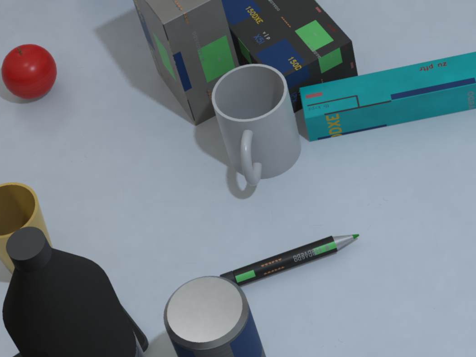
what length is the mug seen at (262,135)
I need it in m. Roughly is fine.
0.1

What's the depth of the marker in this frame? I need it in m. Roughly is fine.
1.3

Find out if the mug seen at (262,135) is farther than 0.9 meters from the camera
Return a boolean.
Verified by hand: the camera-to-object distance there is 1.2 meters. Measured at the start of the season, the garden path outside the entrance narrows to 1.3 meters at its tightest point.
True

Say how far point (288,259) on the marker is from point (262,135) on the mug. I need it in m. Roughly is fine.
0.1

